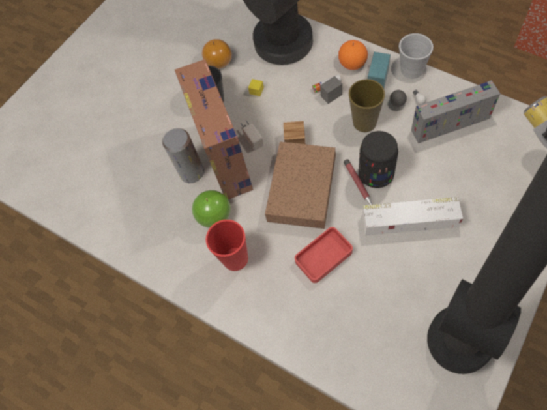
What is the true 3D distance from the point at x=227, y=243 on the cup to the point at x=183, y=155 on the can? It's about 186mm.
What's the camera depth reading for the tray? Depth: 1064mm.
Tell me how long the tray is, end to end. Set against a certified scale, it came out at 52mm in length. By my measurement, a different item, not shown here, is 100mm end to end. That's given as 52mm.
